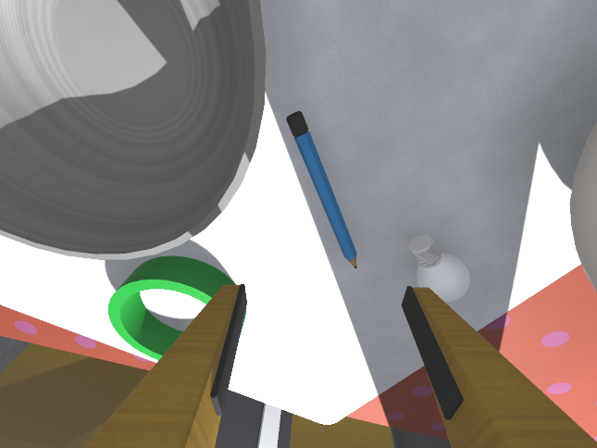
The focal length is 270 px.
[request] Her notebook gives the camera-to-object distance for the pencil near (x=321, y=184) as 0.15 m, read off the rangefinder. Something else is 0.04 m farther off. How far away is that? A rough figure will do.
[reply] 0.19 m
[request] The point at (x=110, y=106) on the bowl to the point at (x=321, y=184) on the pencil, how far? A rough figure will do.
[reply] 0.12 m
